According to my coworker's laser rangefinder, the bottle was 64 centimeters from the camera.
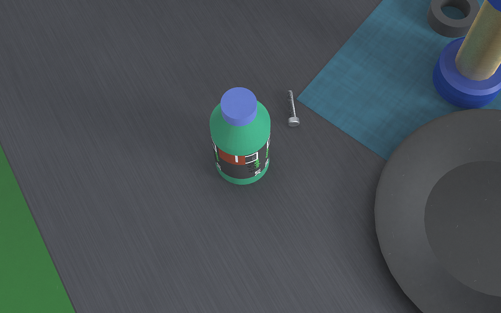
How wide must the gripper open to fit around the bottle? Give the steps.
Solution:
Depth: about 64.0 cm, as given
Edges: (211, 135), (269, 135)
Size in the image = 269 - 211 = 58 px
Focal length: about 620 px
Actual size = depth * size in the image / focal length = 64.0 * 58 / 620 = 6.0 cm
